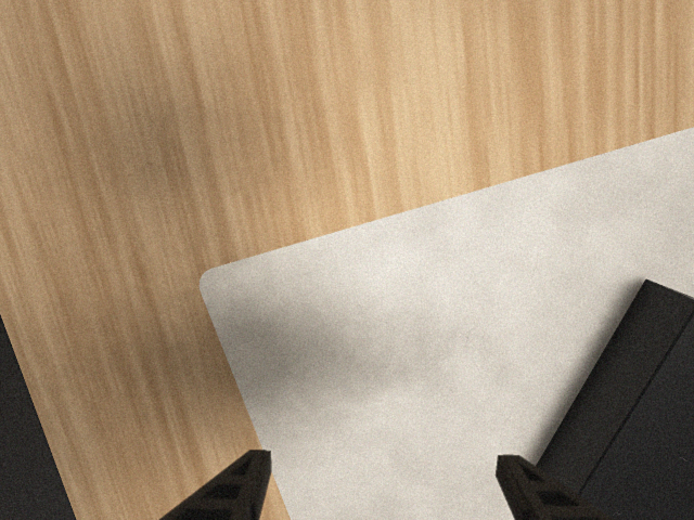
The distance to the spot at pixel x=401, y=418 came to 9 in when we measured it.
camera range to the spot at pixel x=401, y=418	9 in
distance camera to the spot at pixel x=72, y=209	8 in
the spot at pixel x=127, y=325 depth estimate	9 in
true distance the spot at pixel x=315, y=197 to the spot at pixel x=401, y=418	5 in
